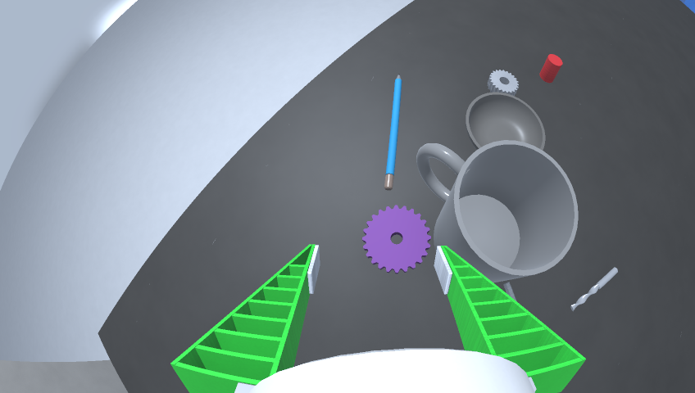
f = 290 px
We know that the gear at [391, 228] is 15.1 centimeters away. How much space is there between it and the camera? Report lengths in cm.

15.1 centimeters

